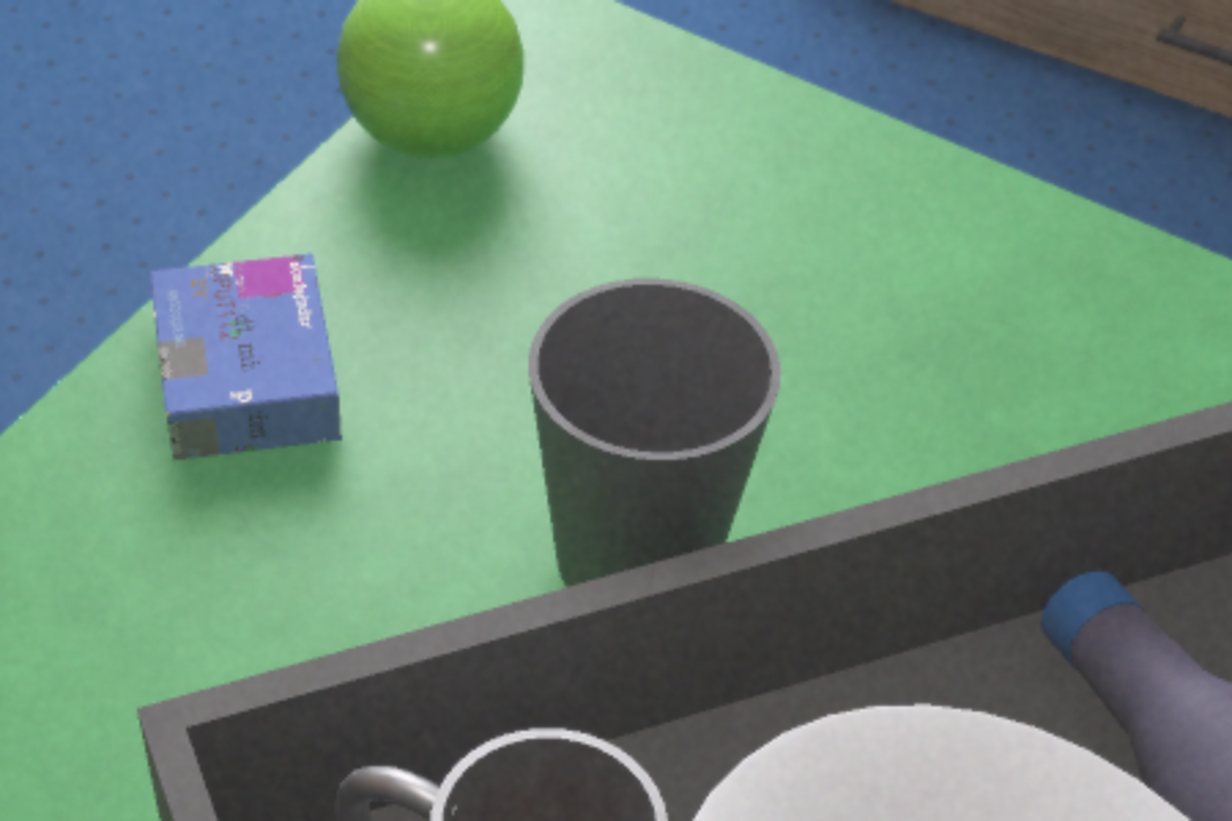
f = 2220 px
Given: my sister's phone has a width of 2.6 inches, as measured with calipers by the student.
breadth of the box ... 2.3 inches
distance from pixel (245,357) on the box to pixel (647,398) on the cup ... 5.9 inches
